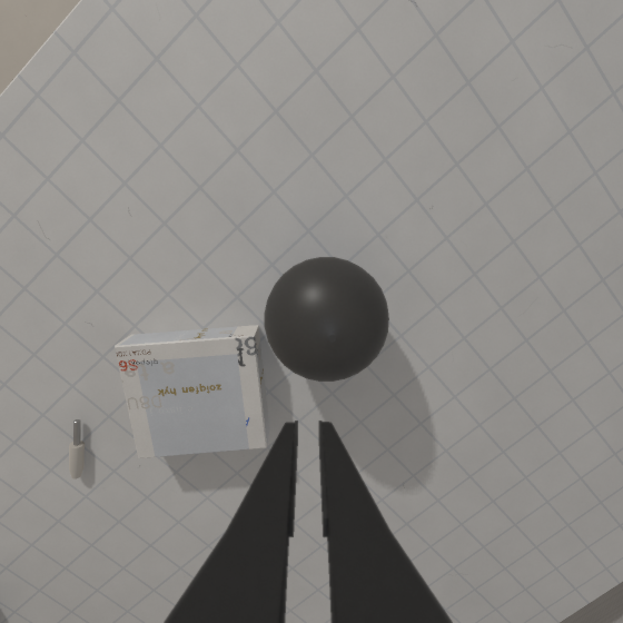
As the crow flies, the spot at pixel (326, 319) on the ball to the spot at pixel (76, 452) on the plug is 20 cm.
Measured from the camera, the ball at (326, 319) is 16 cm away.
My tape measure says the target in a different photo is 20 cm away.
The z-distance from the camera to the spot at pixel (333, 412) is 24 cm.
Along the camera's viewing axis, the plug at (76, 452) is 23 cm out.
